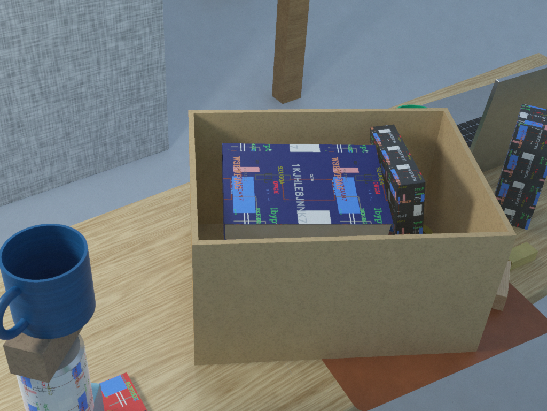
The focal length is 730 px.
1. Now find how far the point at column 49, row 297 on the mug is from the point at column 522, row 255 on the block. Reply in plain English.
The distance from the point at column 522, row 255 on the block to the point at column 49, row 297 on the mug is 784 mm.
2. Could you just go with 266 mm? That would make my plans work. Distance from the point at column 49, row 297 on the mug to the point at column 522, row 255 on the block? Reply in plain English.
Going straight from the point at column 522, row 255 on the block to the point at column 49, row 297 on the mug covers 784 mm.
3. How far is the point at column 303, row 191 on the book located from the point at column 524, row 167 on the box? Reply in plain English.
The direct distance between the point at column 303, row 191 on the book and the point at column 524, row 167 on the box works out to 424 mm.
